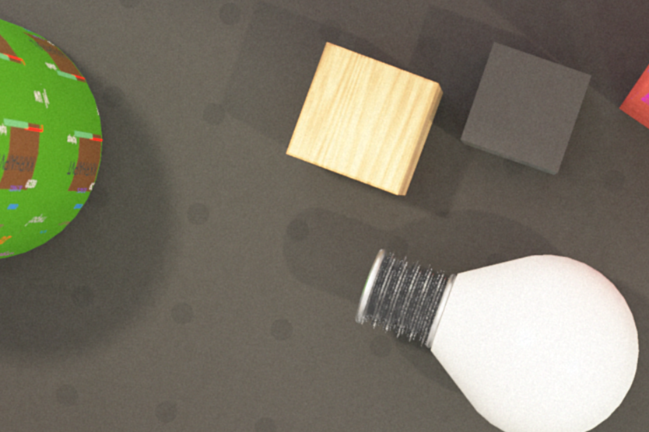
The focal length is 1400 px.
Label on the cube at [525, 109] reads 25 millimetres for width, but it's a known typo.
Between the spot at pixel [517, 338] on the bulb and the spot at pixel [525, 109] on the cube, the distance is 75 millimetres.
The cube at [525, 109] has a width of 32 millimetres.
